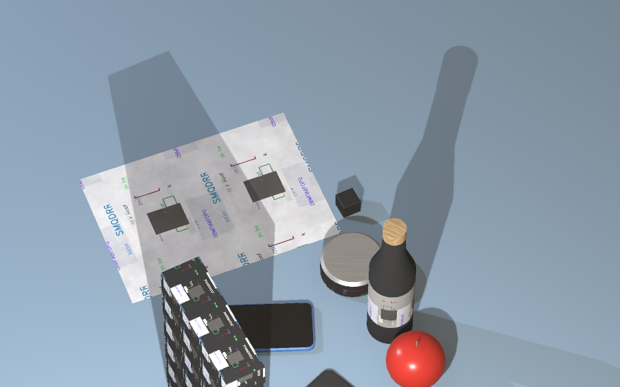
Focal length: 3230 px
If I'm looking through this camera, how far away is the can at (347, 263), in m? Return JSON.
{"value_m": 4.23}
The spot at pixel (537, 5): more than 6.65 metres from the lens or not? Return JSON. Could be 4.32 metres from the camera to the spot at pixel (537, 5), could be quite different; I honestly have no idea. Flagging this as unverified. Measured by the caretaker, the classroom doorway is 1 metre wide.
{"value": false}
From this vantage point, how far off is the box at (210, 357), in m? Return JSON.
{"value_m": 3.87}
